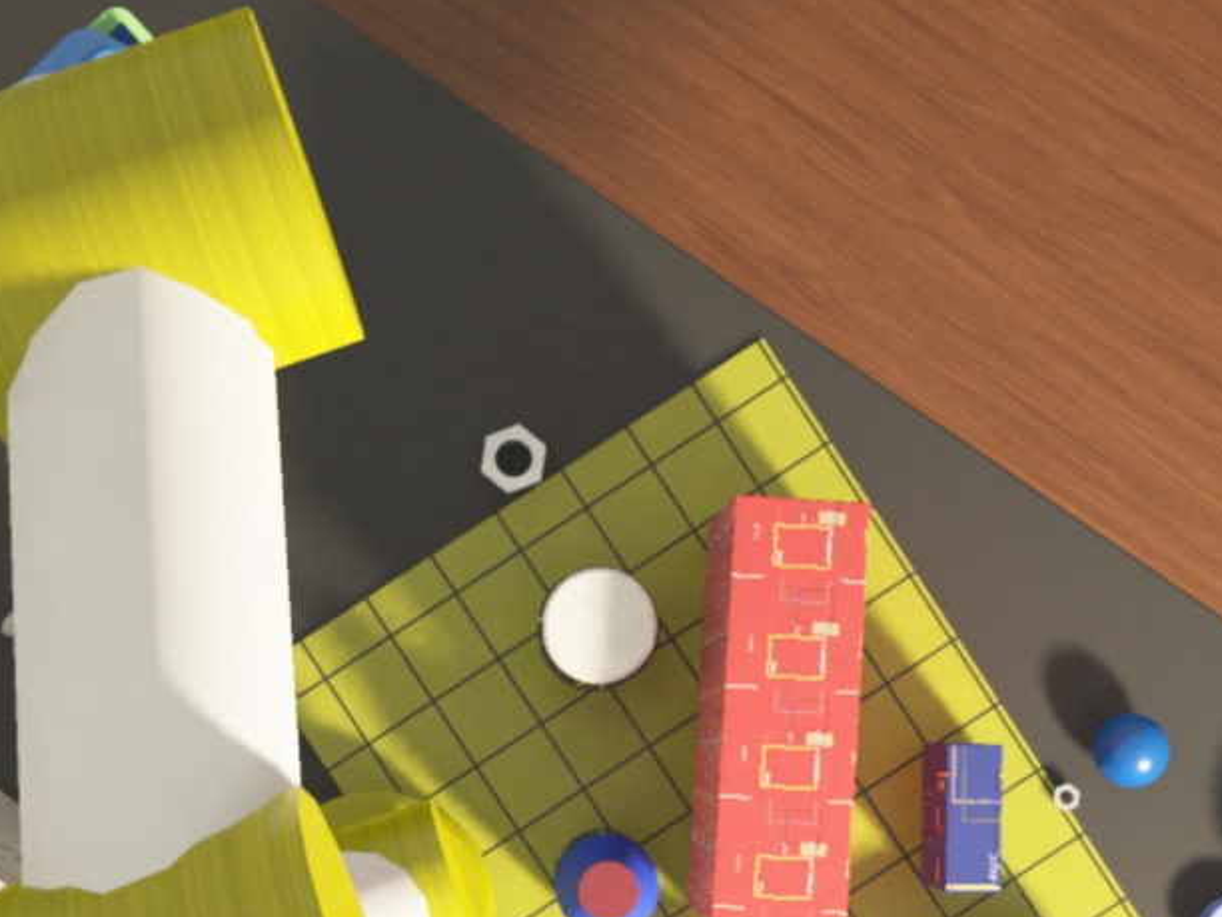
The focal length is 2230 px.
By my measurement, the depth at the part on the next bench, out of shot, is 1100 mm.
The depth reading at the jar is 1091 mm.
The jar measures 59 mm across.
